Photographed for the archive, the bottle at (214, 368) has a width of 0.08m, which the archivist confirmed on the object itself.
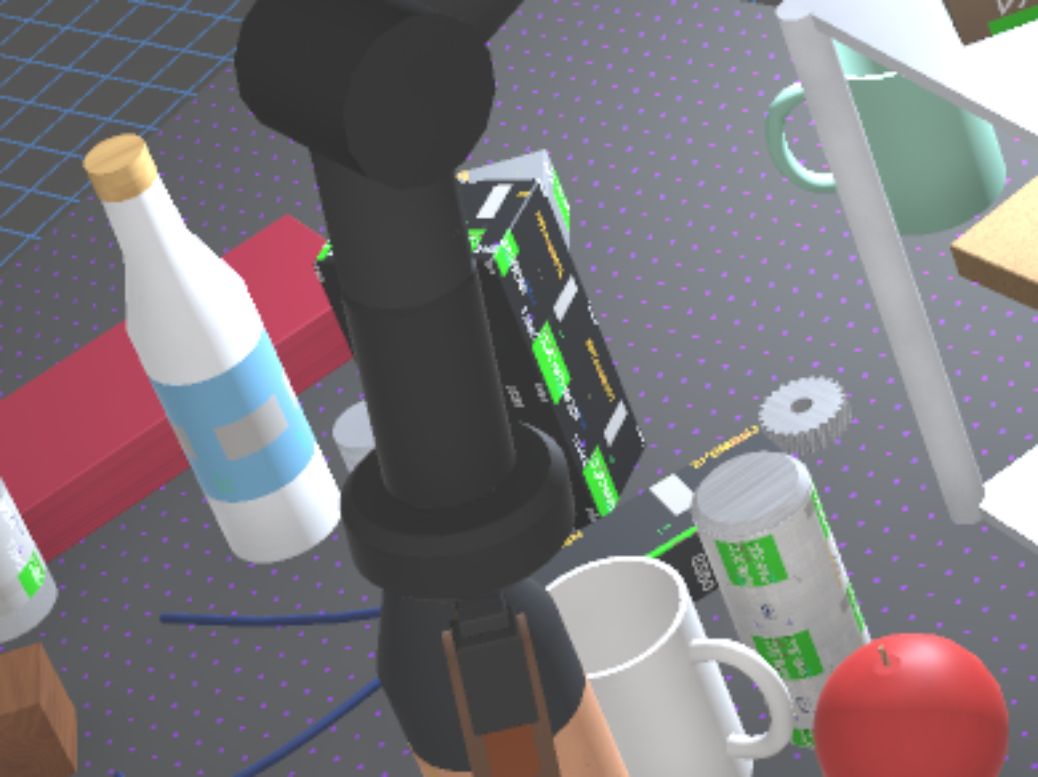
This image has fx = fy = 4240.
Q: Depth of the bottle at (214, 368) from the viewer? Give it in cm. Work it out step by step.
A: Real size ≈ 8.0 cm (from the question)
Endpoints: (146, 373), (259, 319)
Apparent size = sqrt((259 - 146)^2 + (373 - 319)^2) = 125 px
Depth = focal length * real size / apparent size = 4240 * 8.0 / 125 = 271.4 cm
